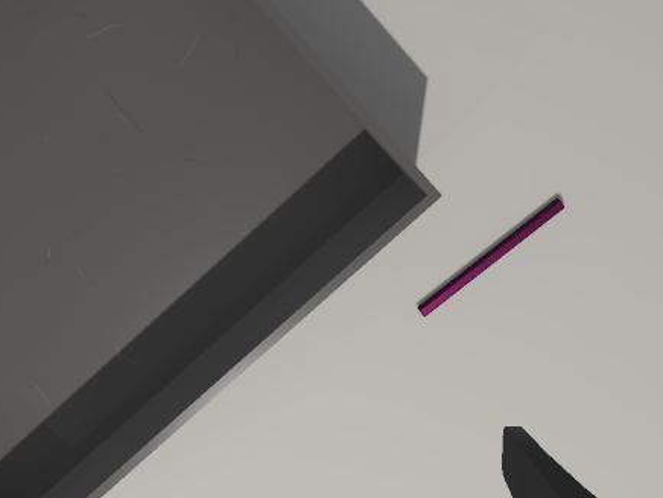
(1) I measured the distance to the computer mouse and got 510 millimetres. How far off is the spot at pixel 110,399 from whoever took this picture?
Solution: 318 millimetres
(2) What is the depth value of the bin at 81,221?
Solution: 304 millimetres
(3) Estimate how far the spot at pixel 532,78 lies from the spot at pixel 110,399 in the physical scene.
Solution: 191 millimetres
